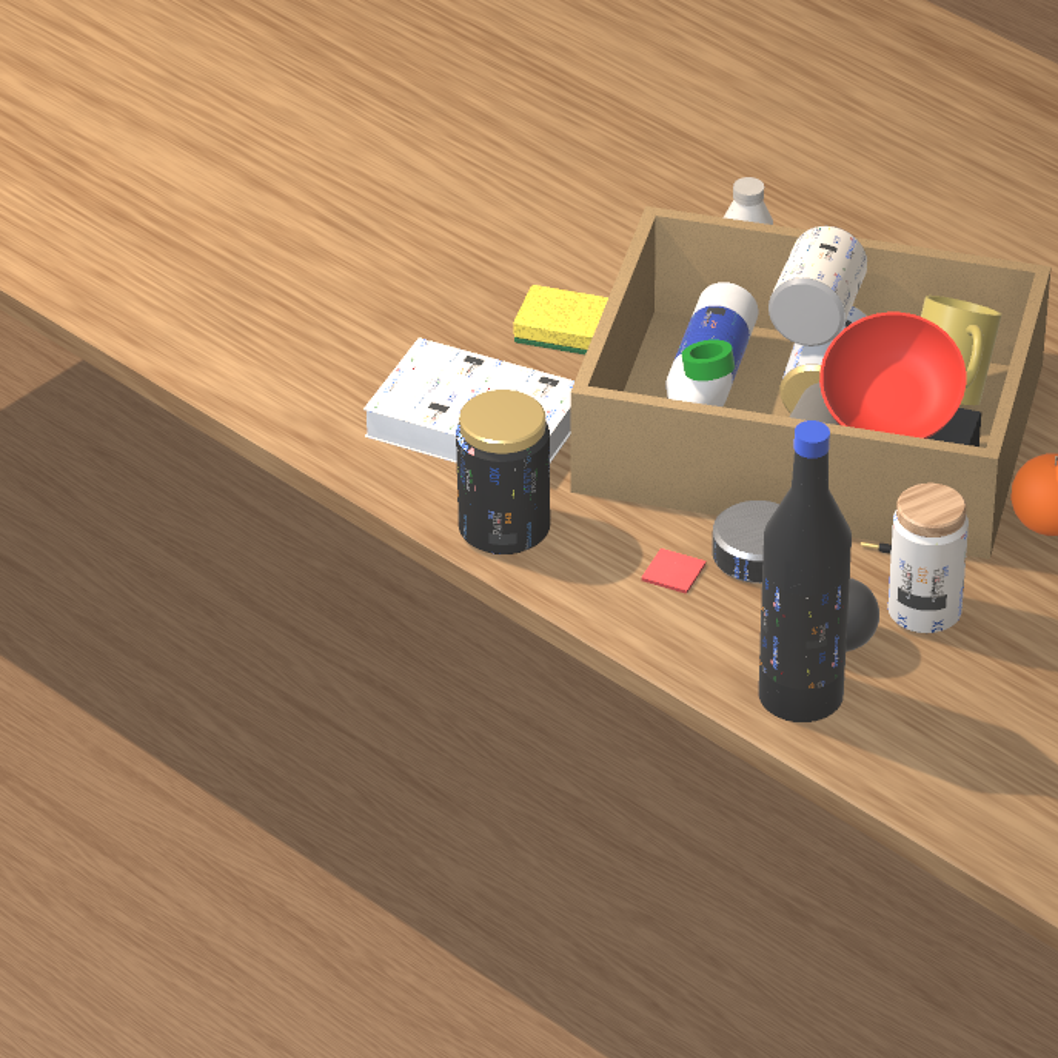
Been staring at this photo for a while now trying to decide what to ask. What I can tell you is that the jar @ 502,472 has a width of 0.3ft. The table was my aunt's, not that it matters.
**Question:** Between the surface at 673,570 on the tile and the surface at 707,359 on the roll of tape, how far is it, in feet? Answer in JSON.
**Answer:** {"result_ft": 0.8}

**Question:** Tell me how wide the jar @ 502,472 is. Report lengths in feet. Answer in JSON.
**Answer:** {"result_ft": 0.3}

